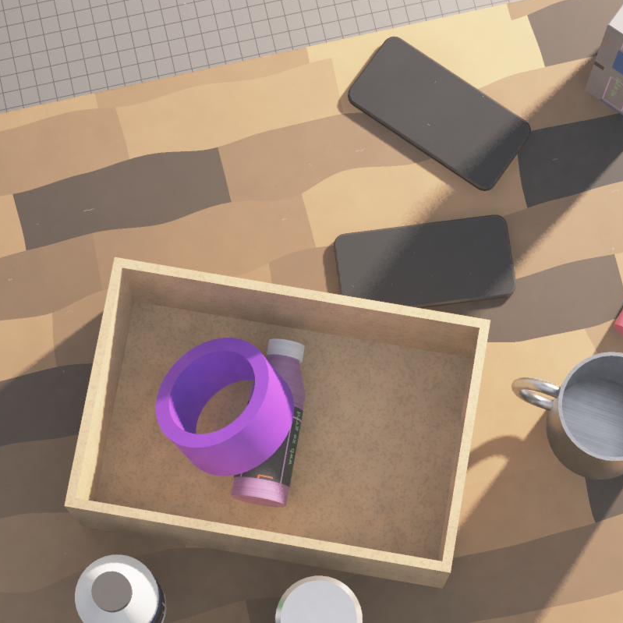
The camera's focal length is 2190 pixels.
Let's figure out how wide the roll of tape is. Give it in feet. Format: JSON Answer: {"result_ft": 0.3}
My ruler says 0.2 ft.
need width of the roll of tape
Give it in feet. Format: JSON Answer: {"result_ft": 0.2}
